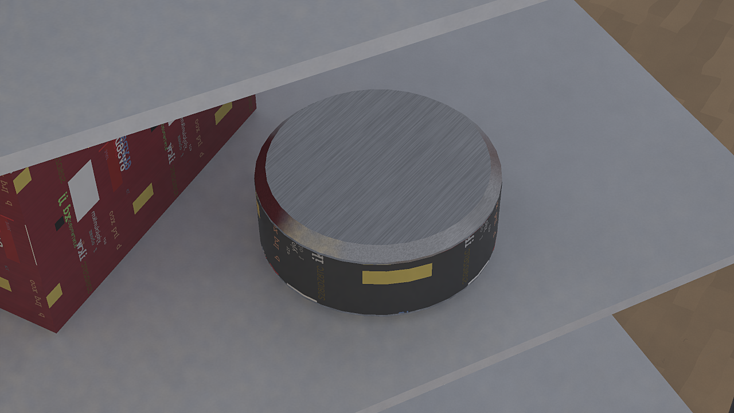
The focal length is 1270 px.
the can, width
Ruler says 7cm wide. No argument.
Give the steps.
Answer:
Physical span = 7.0 cm (given)
There's nothing to calculate: the width is 7.0 cm.
